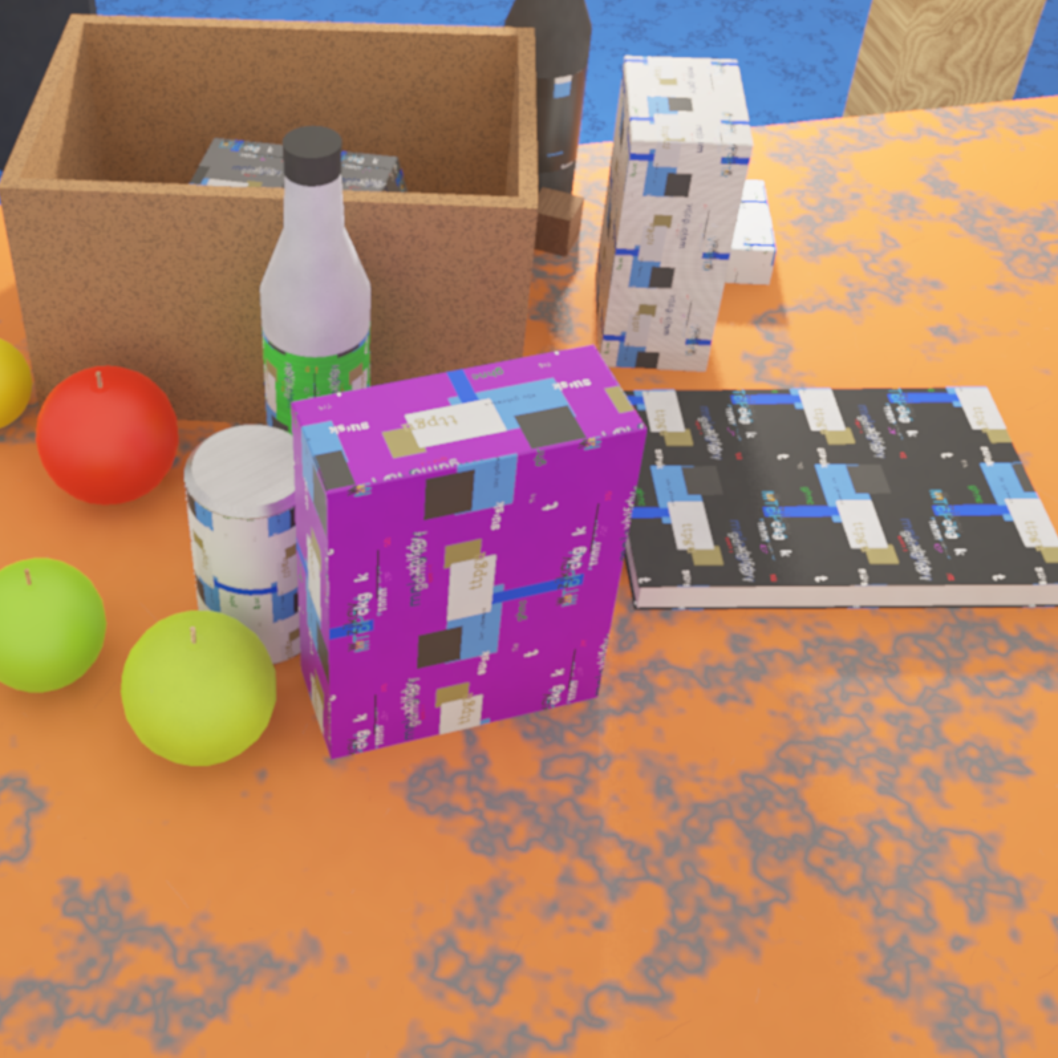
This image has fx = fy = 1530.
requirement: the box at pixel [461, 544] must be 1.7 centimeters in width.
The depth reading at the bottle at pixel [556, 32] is 101.2 centimeters.
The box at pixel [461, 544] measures 16.1 centimeters across.
